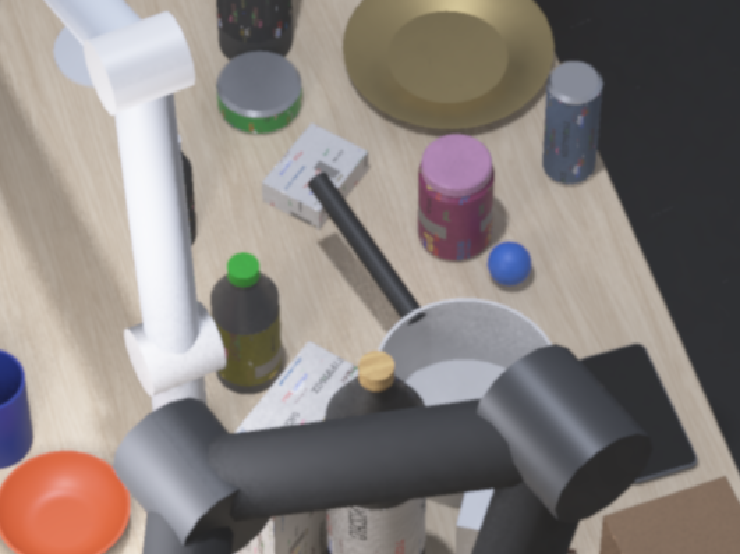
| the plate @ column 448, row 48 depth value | 3.4 metres |
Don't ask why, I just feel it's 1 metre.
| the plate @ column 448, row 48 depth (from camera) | 3.4 metres |
